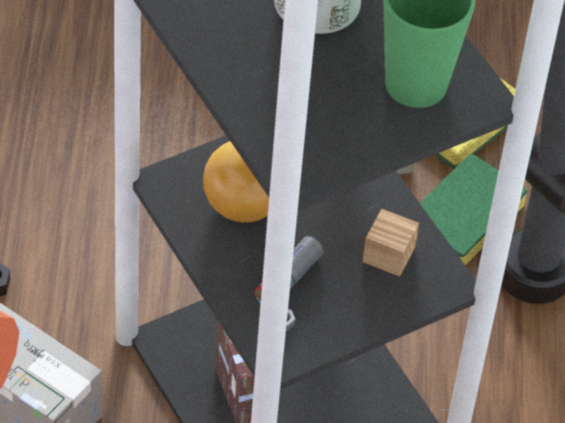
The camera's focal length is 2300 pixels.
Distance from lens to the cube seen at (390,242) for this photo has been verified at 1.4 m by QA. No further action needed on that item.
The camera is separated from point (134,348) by 1.59 m.
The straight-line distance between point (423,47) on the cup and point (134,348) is 0.45 m.
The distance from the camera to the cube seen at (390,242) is 1.4 m.
